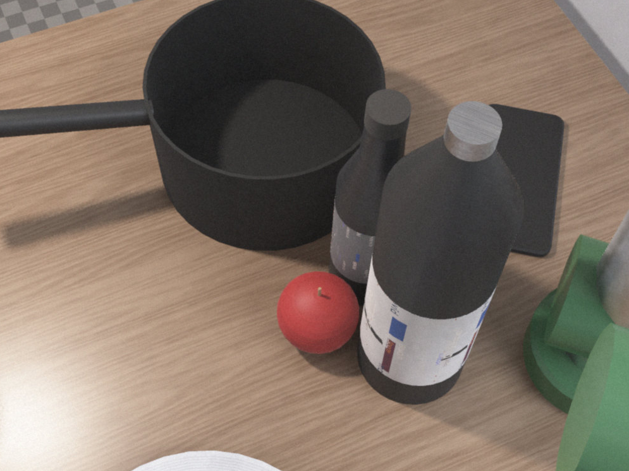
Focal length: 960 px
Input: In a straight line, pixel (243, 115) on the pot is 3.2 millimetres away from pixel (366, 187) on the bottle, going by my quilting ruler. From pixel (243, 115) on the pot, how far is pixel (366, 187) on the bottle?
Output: Roughly 265 millimetres. The 3.2 millimetres figure must have the wrong number or unit.
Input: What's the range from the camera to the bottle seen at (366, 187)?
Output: ~684 millimetres
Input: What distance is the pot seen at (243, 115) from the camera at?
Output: ~914 millimetres
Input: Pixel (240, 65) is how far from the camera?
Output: ~917 millimetres
